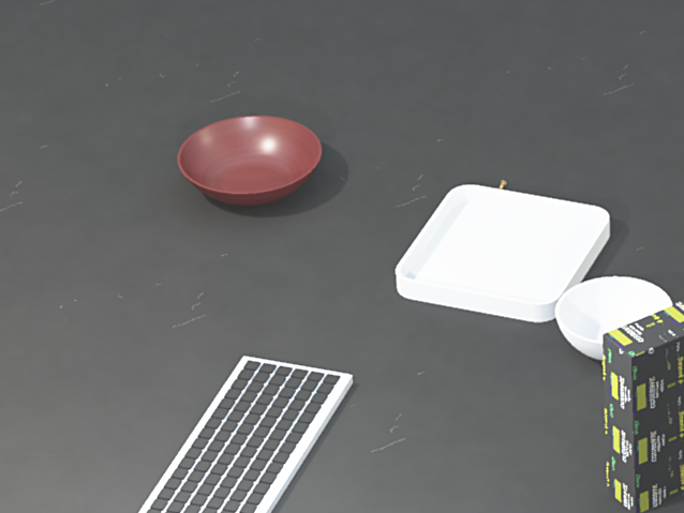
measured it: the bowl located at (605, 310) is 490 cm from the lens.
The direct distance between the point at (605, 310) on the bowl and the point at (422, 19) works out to 72 cm.
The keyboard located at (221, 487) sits 467 cm from the camera.
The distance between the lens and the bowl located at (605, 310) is 490 cm.
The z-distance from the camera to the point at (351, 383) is 483 cm.
